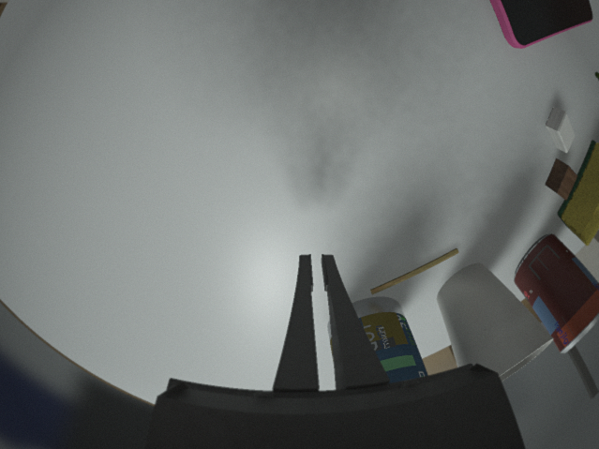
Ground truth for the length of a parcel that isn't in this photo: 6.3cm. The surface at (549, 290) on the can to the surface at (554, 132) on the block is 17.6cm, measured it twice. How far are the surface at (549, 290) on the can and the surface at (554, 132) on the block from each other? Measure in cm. 17.6
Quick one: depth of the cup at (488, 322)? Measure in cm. 14.9
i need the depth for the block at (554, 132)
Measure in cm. 11.5
